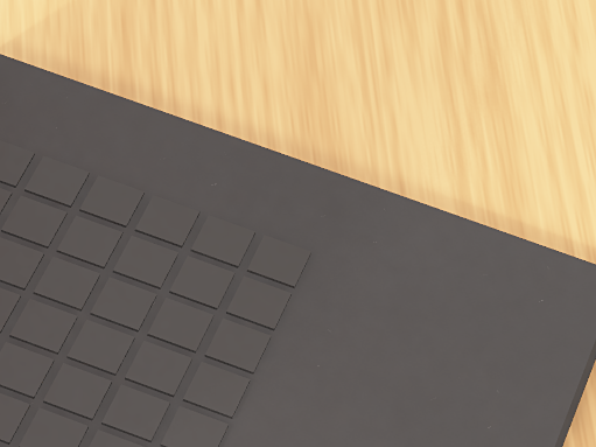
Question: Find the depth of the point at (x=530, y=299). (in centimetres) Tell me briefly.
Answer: Roughly 96.6 centimetres from the viewpoint.

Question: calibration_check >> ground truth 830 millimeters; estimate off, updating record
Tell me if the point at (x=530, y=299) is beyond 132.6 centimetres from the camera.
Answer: nope

